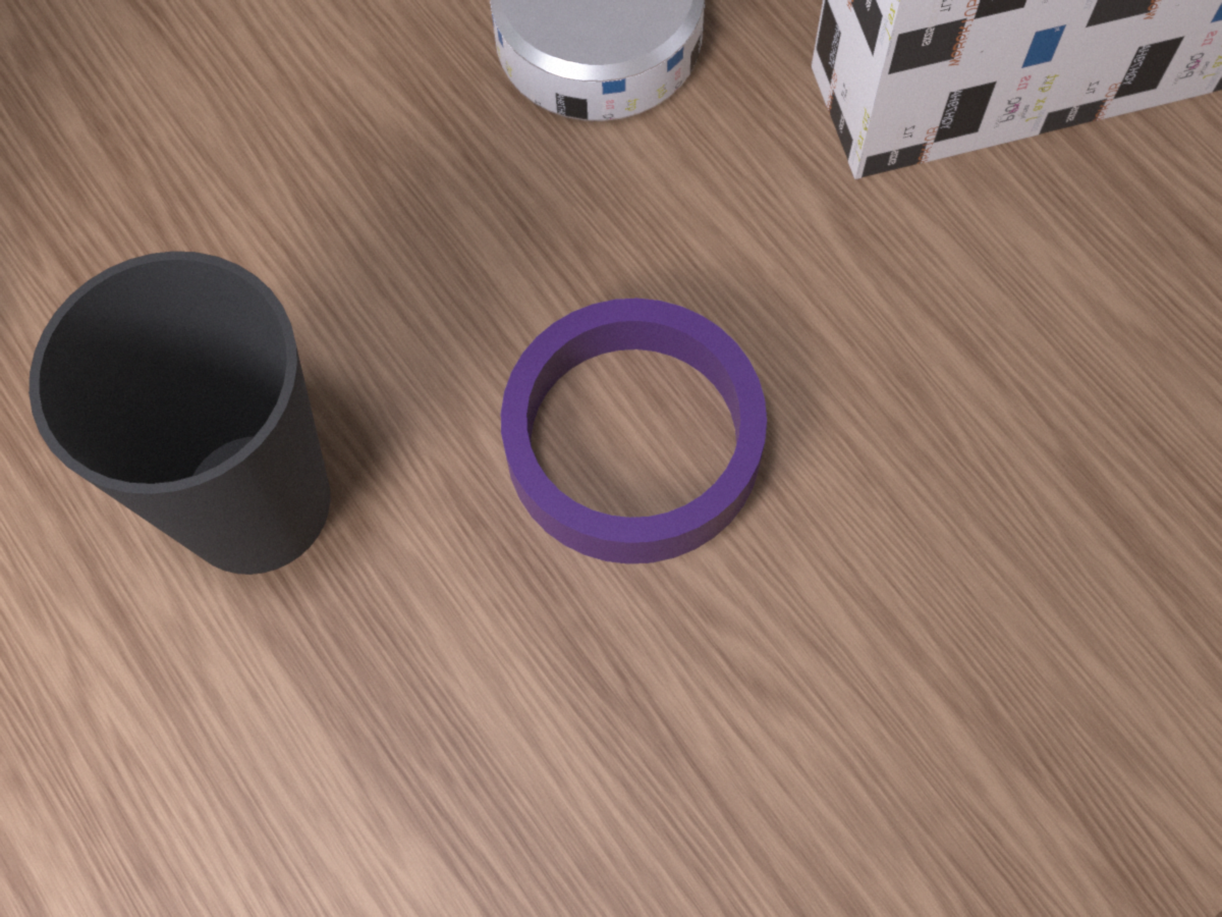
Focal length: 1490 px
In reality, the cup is 76 millimetres wide.
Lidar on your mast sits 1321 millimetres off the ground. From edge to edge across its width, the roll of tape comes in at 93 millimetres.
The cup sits 517 millimetres from the camera.
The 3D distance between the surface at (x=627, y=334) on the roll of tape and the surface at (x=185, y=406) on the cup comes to 160 millimetres.
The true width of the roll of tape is 93 millimetres.
